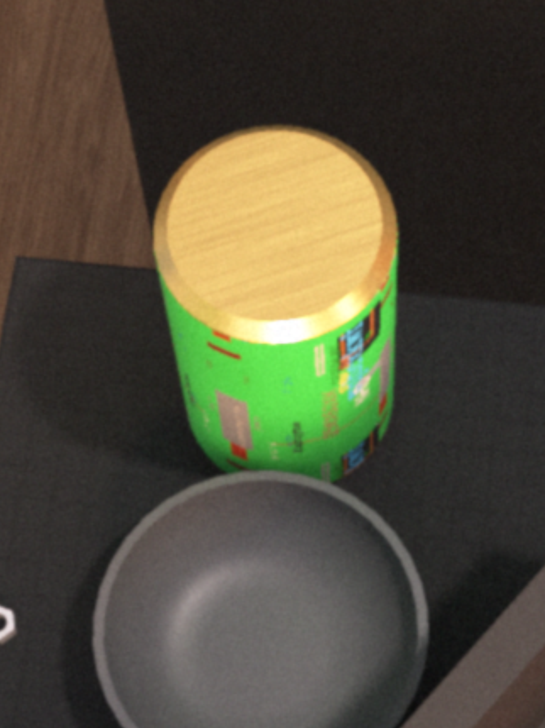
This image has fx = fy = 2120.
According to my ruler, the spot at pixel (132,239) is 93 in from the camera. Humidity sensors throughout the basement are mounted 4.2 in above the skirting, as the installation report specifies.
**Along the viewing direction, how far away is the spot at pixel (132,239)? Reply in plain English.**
Seen from the camera, the spot at pixel (132,239) lies at a depth of 93 in.

